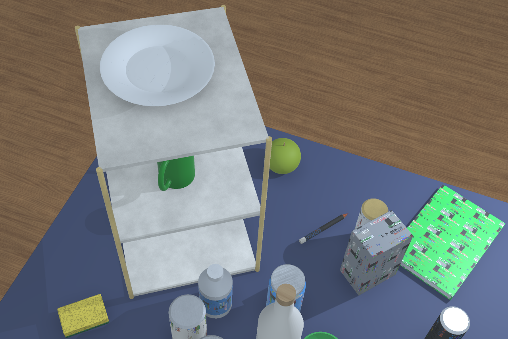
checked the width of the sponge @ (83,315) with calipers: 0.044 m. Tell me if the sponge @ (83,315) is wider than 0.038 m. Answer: Yes
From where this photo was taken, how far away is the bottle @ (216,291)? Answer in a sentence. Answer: In camera coordinates, the bottle @ (216,291) has a depth of 0.893 m.
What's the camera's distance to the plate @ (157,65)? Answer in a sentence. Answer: The depth of the plate @ (157,65) is 0.802 m.
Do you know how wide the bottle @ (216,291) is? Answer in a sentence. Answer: In reality, the bottle @ (216,291) is 0.045 m wide.
